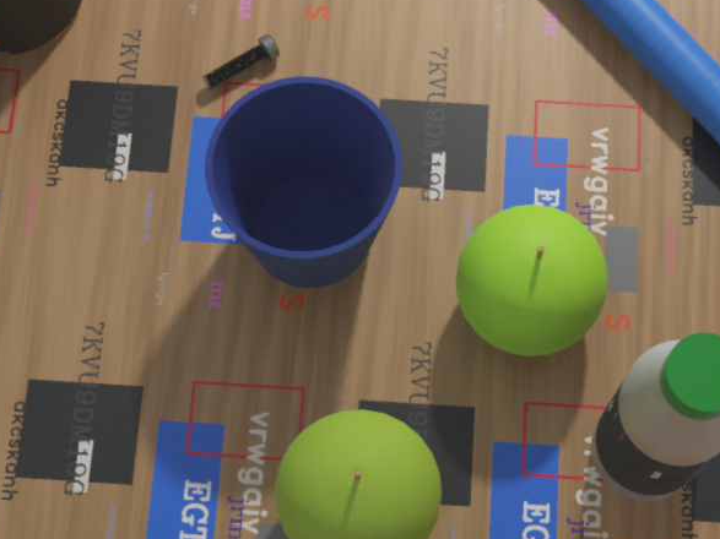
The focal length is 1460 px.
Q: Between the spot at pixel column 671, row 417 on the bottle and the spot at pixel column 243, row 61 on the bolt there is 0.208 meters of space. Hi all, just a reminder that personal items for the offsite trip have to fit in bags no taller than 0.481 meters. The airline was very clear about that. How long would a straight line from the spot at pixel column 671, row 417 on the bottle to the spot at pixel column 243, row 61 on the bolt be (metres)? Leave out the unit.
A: 0.208
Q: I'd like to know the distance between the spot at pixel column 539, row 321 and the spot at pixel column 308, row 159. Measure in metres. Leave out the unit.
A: 0.102
